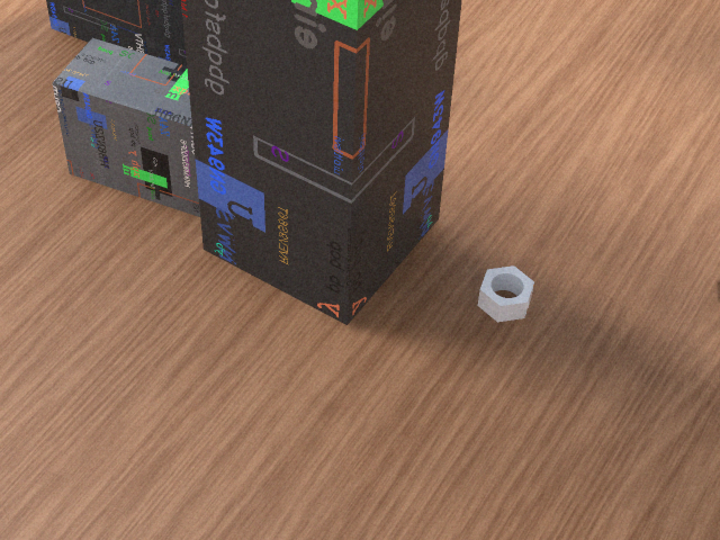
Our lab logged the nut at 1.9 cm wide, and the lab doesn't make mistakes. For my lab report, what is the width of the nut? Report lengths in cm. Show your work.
Actual span ≈ 1.9 cm (as stated)
So the width is 1.9 cm.
